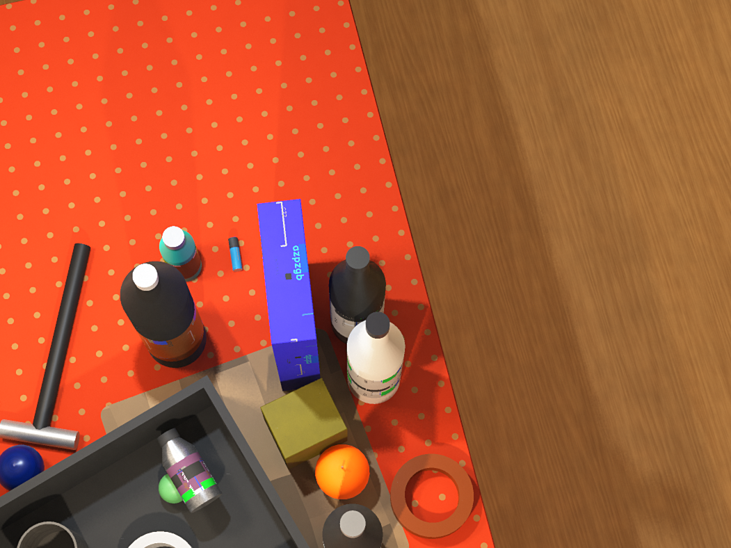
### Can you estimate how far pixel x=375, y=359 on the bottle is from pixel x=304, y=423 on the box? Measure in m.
0.17

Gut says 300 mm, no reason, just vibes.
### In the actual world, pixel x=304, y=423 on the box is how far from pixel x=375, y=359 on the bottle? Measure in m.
0.17

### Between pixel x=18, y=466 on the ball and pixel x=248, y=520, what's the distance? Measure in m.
0.33

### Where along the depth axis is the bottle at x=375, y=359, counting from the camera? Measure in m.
1.7

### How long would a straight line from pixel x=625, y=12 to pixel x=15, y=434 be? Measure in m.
1.81

